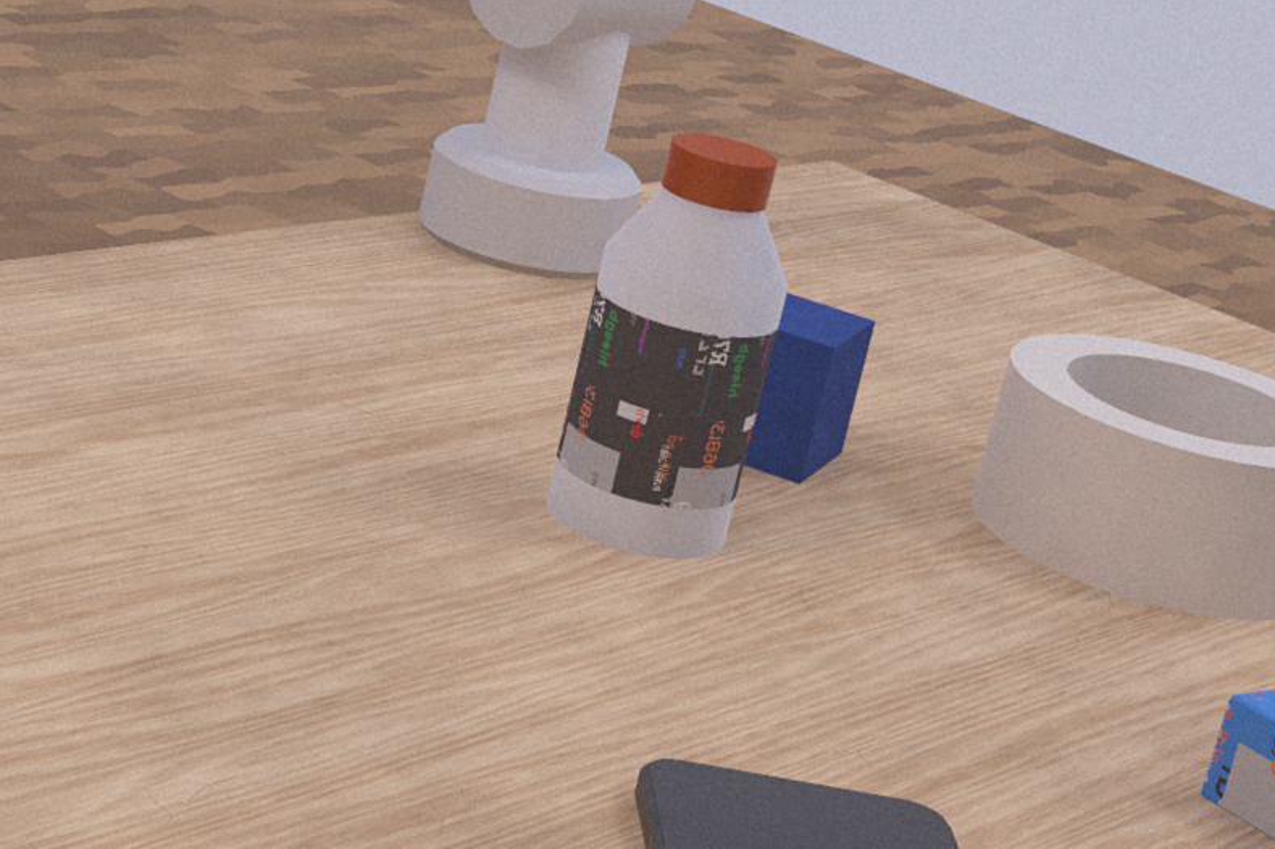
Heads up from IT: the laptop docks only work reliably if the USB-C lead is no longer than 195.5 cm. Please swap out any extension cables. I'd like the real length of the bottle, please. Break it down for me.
Distance from the camera ≈ 96.5 cm
Edges: (625, 551), (728, 139)
Span in the image = √((728 − 625)² + (551 − 139)²) = 425 px
Focal length ≈ 3500 px
Physical span = distance from the camera × span in the image / focal length = 96.5 × 425 / 3500 = 11.7 cm
